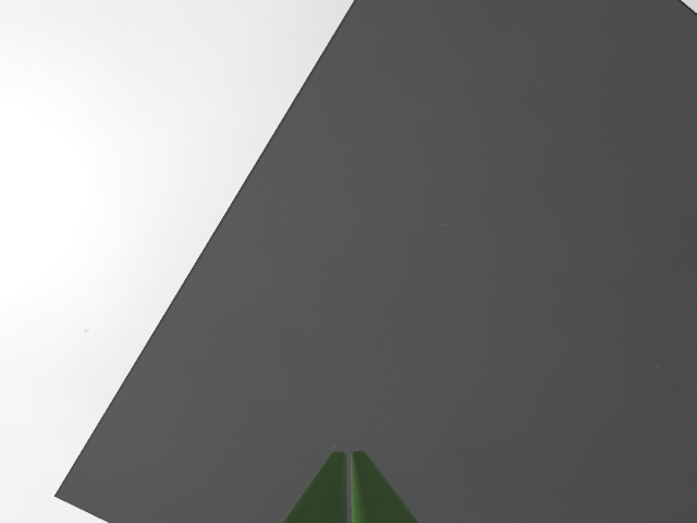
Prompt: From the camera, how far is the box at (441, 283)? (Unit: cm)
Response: 18.2 centimeters

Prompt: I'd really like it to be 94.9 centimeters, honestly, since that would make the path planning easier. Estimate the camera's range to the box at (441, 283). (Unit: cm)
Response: 18.2 centimeters

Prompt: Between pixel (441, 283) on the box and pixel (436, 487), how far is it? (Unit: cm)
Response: 8 centimeters

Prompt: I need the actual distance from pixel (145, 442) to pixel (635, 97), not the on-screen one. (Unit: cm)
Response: 19.5 centimeters

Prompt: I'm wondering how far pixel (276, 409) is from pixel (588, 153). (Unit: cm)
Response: 13.1 centimeters

